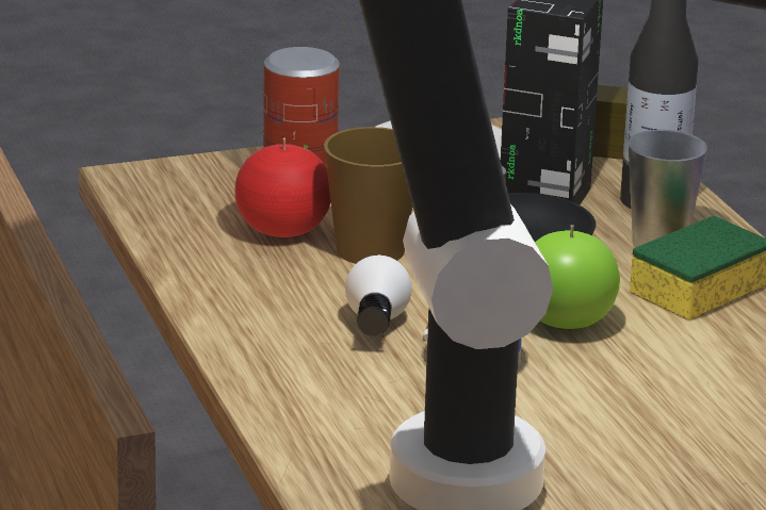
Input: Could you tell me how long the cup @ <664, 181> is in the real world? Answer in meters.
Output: 0.09 m
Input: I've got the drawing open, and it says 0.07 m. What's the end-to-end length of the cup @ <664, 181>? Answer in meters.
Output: 0.07 m
